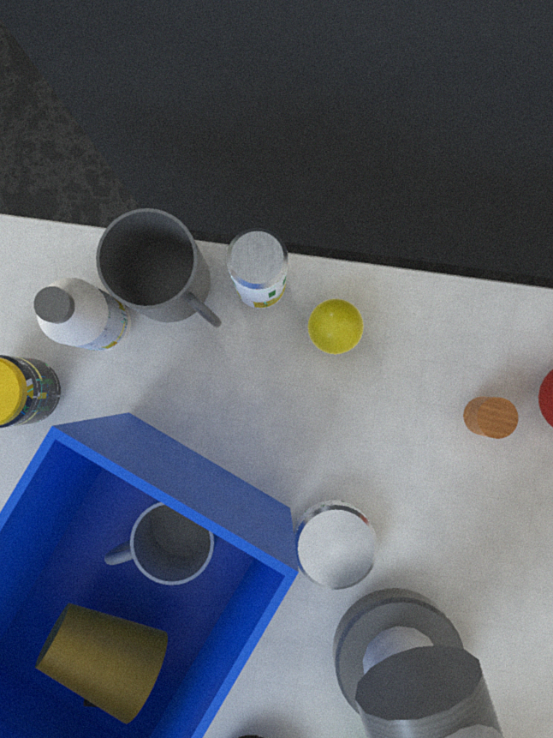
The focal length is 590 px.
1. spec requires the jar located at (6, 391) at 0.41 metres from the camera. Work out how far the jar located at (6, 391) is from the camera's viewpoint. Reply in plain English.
The distance from the camera to the jar located at (6, 391) is 0.538 metres.
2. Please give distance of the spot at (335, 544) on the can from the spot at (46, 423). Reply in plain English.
The vector from the spot at (335, 544) on the can to the spot at (46, 423) has a length of 0.328 metres.
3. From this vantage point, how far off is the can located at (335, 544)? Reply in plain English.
In camera coordinates, the can located at (335, 544) has a depth of 0.596 metres.
